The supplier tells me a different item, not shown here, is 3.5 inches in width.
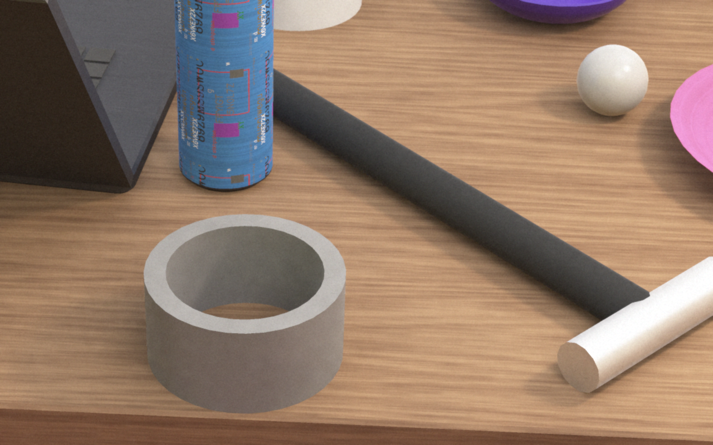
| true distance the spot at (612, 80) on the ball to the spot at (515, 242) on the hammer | 6.6 inches |
